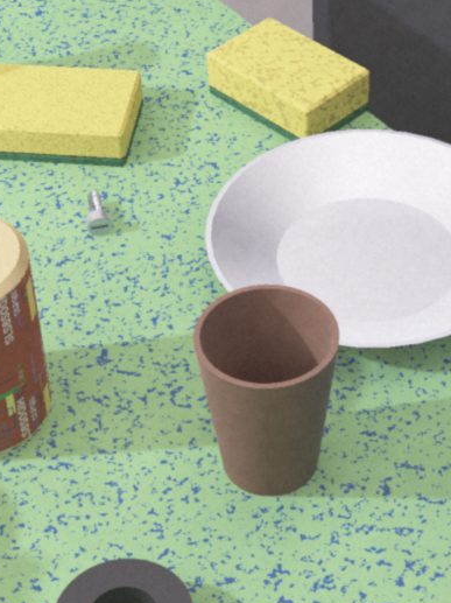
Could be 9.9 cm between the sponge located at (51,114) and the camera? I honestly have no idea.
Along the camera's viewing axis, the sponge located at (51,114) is 101.3 cm out.
